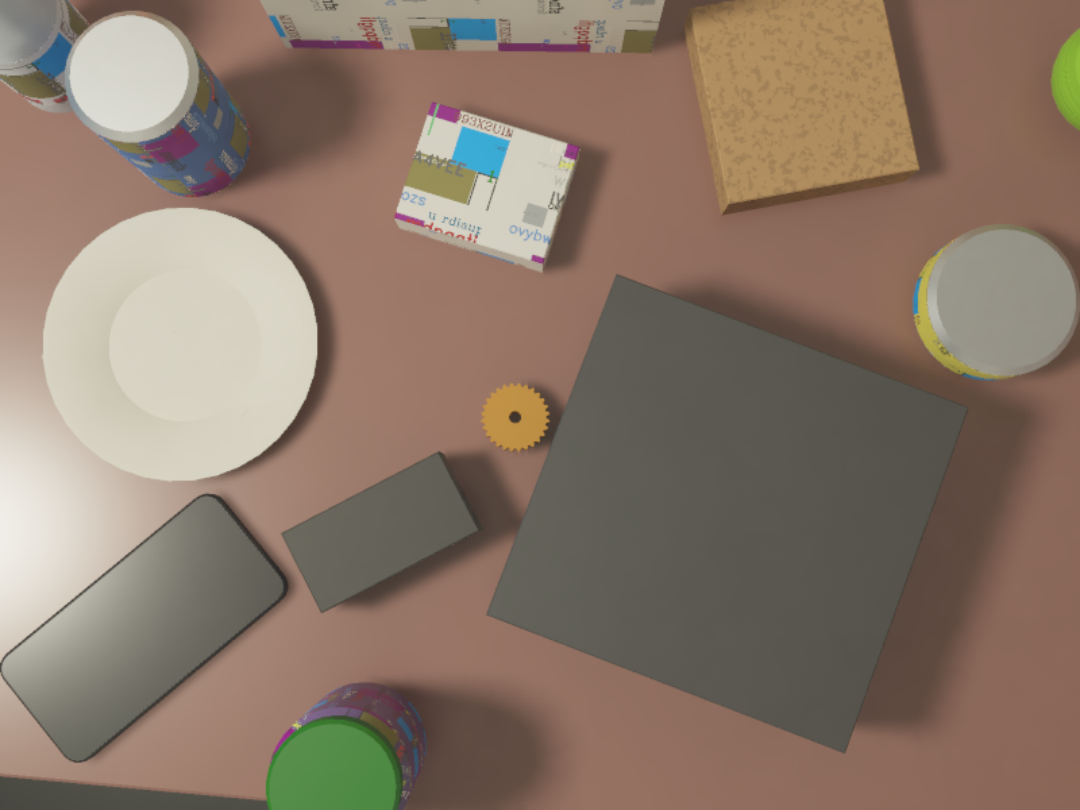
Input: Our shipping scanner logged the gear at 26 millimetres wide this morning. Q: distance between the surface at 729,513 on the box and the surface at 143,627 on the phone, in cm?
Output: Approximately 25.3cm.
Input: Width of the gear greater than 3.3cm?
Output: Nope.
